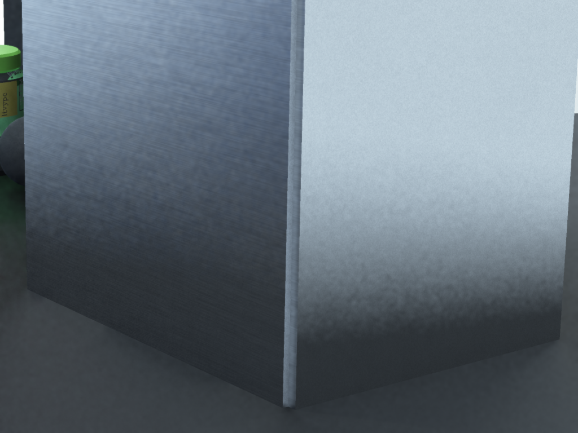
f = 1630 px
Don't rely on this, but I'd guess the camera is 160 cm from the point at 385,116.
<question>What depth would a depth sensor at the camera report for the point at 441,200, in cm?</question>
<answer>about 85 centimetres</answer>
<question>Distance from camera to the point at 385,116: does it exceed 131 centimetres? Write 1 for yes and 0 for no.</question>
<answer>0</answer>
